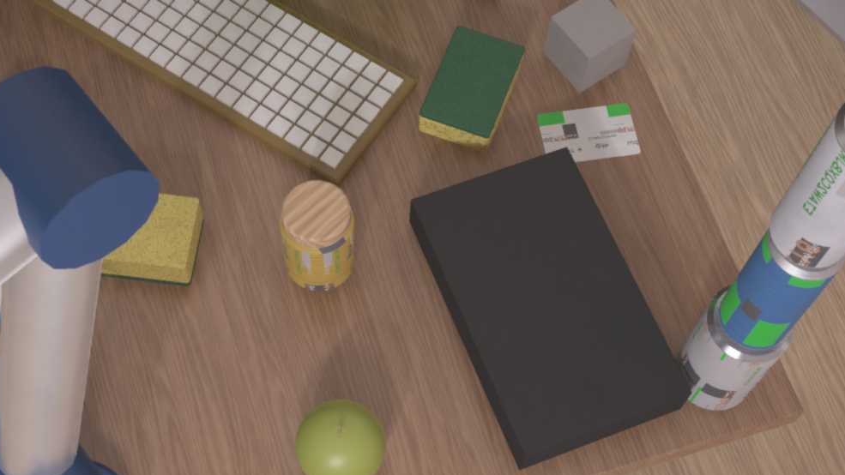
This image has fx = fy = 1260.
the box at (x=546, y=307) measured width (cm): 15.2
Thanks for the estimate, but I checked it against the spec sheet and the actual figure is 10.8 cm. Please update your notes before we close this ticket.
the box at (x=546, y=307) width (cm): 10.8
